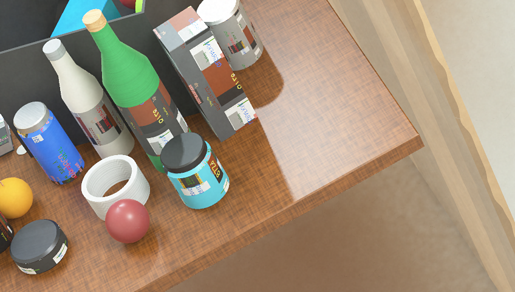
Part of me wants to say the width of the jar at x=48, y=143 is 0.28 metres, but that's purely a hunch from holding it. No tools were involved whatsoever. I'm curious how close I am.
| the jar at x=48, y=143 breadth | 0.06 metres |
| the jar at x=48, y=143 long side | 0.14 metres |
